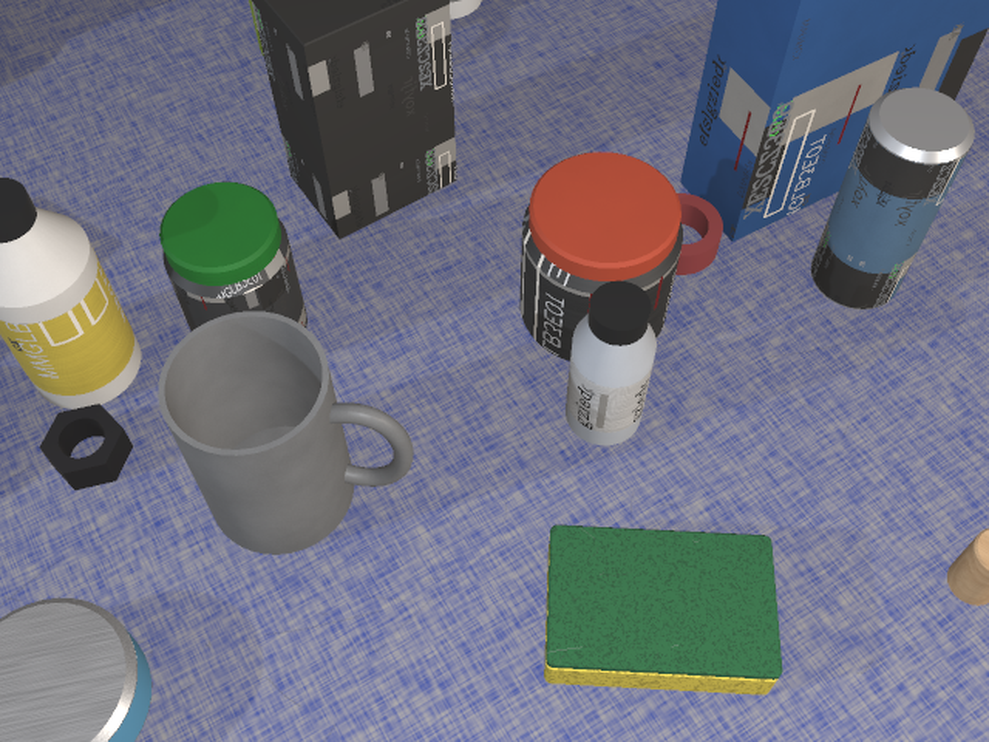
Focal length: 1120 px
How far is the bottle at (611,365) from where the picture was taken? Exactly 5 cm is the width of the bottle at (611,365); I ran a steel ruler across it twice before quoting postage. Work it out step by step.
True size = 5.0 cm (your figure)
Edges: (571, 355), (651, 371)
Apparent size = sqrt((651 - 571)^2 + (371 - 355)^2) = 82 px
Depth = focal length * true size / apparent size = 1120 * 5.0 / 82 = 68.3 cm
